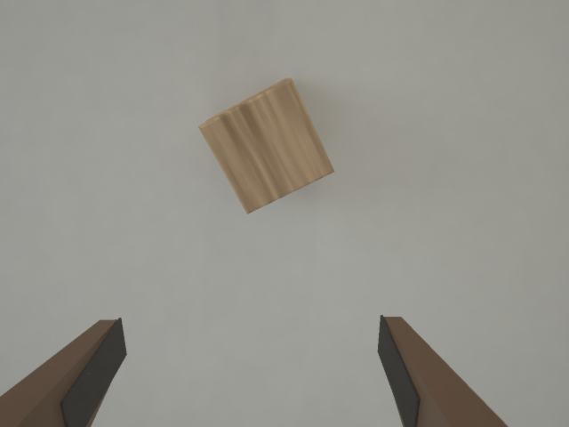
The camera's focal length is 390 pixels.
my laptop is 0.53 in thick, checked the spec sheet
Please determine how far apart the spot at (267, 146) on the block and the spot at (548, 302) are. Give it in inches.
8.8 in
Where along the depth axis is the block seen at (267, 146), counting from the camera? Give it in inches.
7 in
